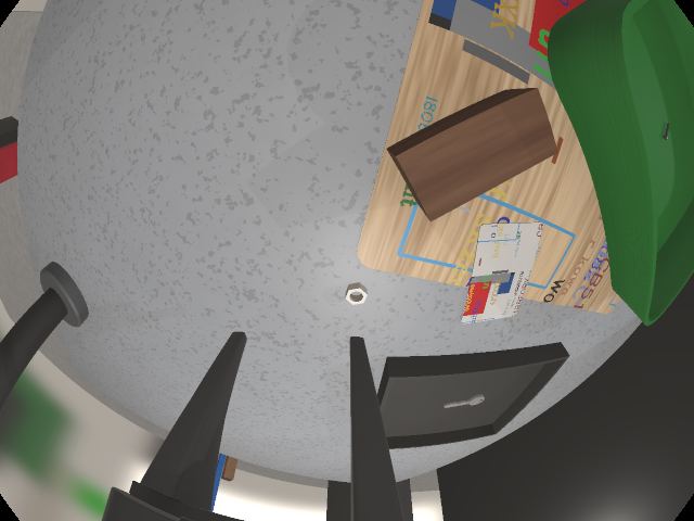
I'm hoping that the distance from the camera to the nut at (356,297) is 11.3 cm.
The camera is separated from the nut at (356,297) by 17.5 cm.
